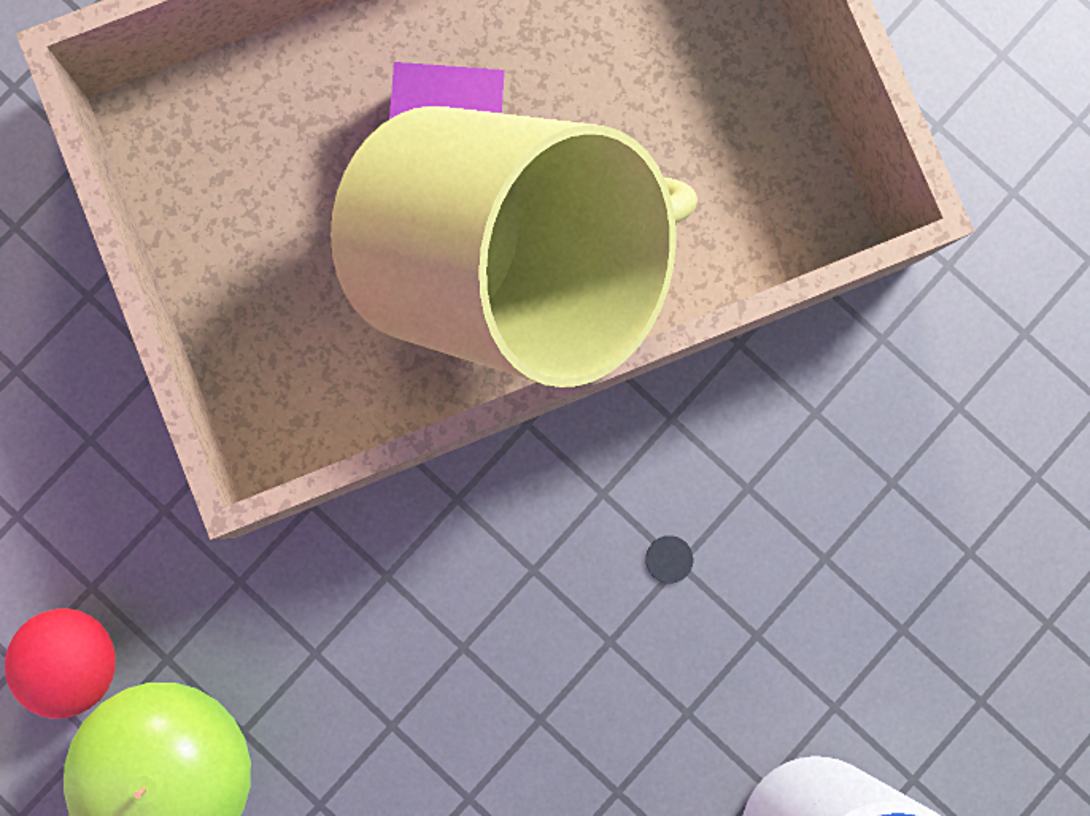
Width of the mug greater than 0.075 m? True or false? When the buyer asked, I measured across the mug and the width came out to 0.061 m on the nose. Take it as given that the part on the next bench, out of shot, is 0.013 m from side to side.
False.

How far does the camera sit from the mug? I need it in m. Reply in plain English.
Depth: 0.438 m.

